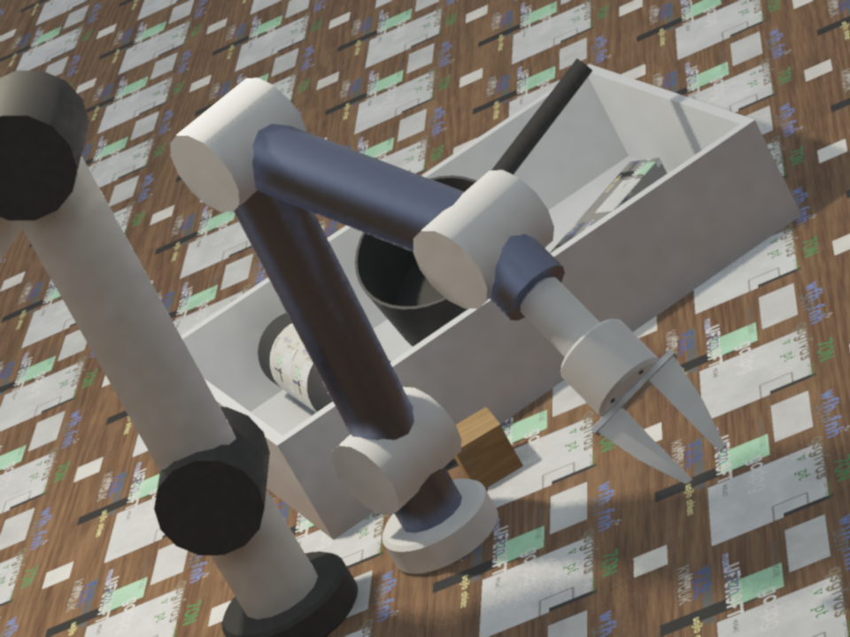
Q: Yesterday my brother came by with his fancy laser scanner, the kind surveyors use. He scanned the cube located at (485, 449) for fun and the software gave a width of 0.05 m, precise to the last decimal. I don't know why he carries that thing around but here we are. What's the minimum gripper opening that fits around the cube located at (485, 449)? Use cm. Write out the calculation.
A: Physical span = 5.0 cm, as given
No estimate is needed, so the answer is 5.0 cm.
